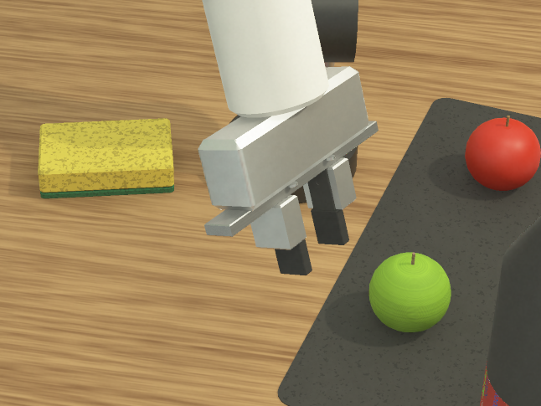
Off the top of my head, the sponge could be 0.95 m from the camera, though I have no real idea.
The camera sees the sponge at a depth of 1.22 m.
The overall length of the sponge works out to 0.11 m.
